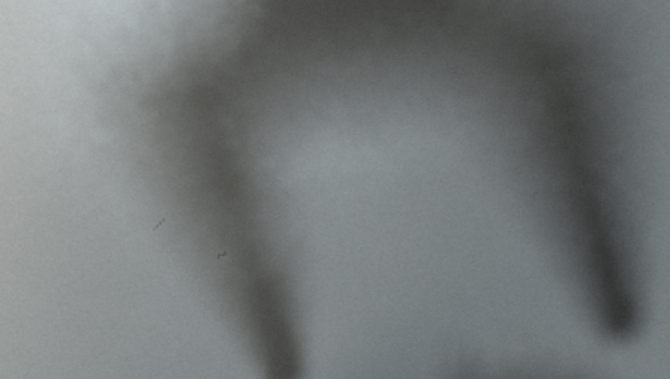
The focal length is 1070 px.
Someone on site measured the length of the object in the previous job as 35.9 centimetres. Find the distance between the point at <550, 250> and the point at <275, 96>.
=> About 4.4 centimetres.
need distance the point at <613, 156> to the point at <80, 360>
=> They're about 7.8 centimetres apart.
